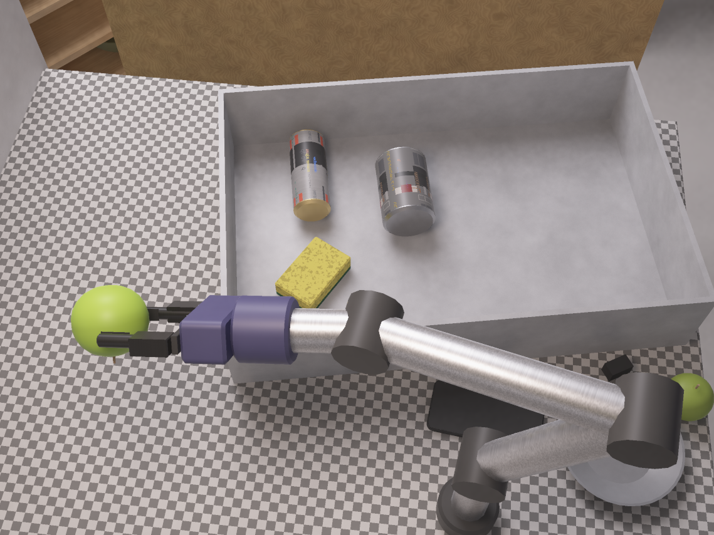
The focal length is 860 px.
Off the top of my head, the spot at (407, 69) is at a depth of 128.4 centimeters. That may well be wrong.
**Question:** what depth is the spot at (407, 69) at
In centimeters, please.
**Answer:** 174.7 centimeters.

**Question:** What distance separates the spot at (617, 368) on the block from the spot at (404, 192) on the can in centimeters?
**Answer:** 36.4 centimeters.

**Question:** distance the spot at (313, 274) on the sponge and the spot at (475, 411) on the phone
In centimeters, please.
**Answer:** 28.2 centimeters.

